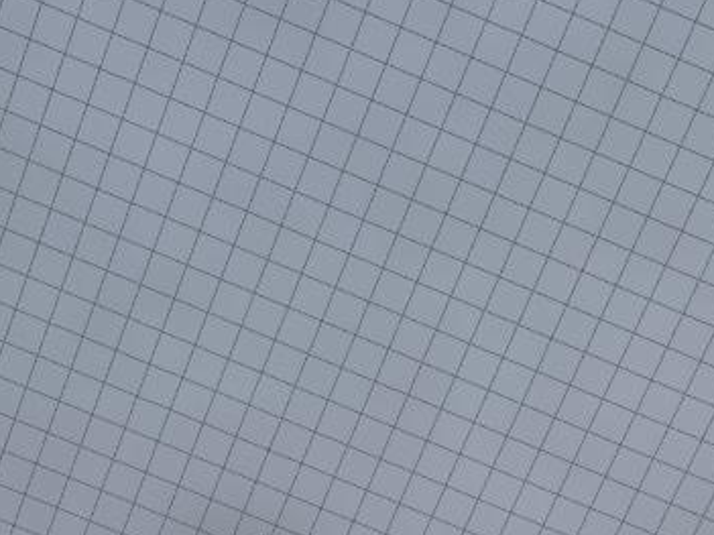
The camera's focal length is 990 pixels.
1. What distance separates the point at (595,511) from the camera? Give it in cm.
24.3
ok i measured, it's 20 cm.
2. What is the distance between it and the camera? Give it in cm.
20
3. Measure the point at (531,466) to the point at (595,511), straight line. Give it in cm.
1.6
